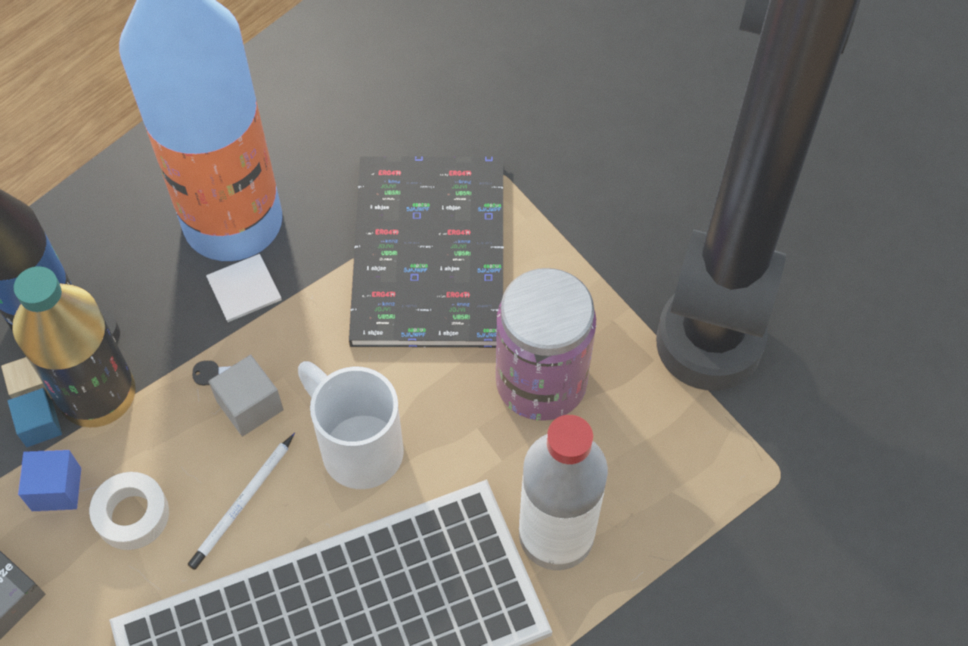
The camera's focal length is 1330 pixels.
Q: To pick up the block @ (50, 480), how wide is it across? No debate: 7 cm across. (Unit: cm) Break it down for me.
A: Real span ≈ 7.0 cm (given)
No estimate is needed, so the answer is 7.0 cm.
